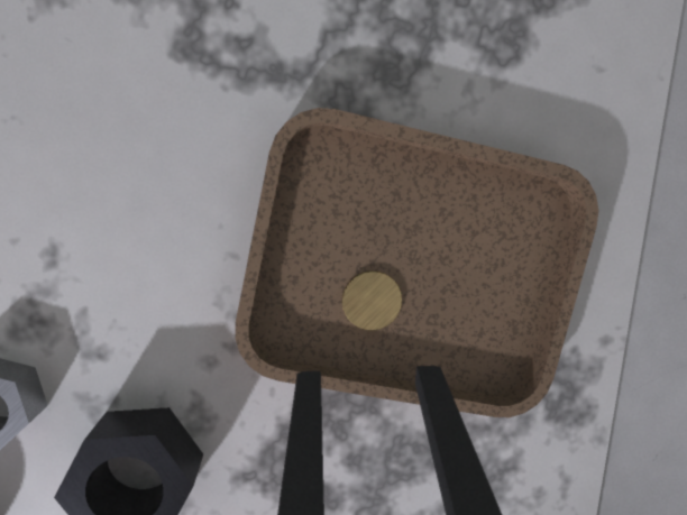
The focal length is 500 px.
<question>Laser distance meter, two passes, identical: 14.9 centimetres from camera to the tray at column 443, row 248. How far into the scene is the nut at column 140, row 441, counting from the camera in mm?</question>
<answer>133</answer>
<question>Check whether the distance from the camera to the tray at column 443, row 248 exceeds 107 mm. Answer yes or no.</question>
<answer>yes</answer>
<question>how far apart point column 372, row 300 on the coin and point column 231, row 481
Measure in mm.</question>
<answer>72</answer>
